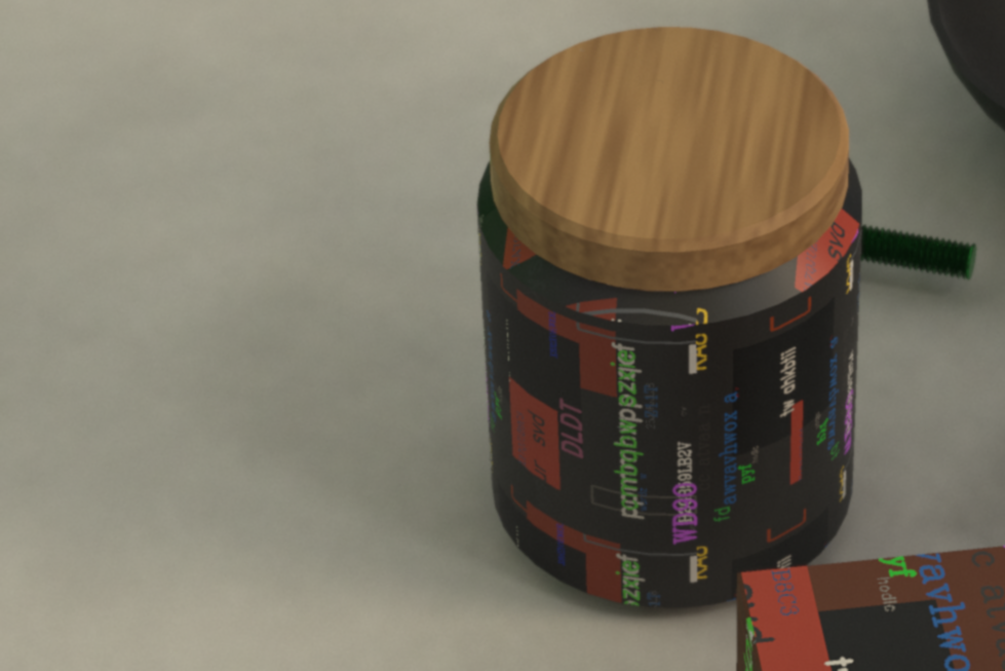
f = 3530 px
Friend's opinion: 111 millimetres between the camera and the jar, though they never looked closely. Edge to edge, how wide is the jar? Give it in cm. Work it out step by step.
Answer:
Depth ~ 80.7 cm
Edge pixels: (482, 317), (858, 317)
Size in the image = 858 - 482 = 376 px
True size = depth * size in the image / focal length = 80.7 * 376 / 3530 = 8.6 cm
